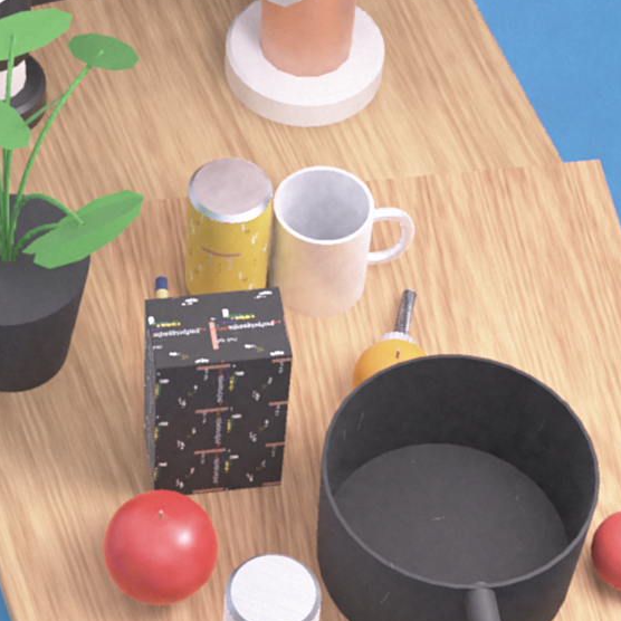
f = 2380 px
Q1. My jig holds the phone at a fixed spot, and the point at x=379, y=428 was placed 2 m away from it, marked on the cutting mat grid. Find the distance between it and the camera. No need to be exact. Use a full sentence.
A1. The point at x=379, y=428 sits 2 m from the camera.

